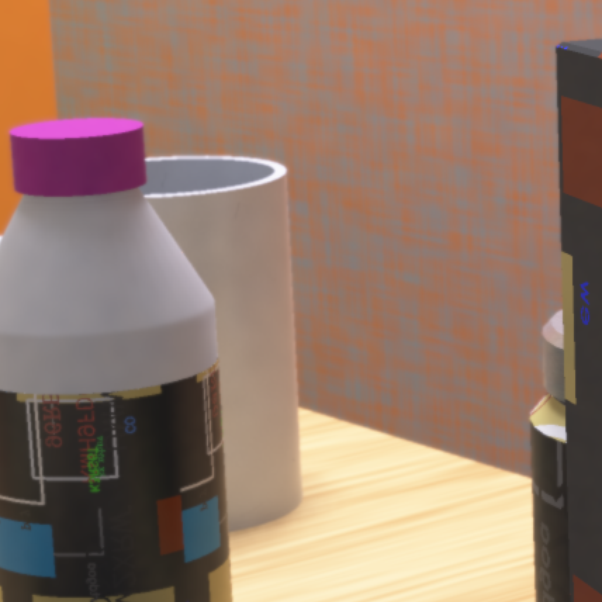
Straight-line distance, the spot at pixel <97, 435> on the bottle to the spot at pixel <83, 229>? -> 0.045 metres
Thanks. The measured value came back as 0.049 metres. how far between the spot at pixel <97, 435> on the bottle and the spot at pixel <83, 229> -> 0.049 metres
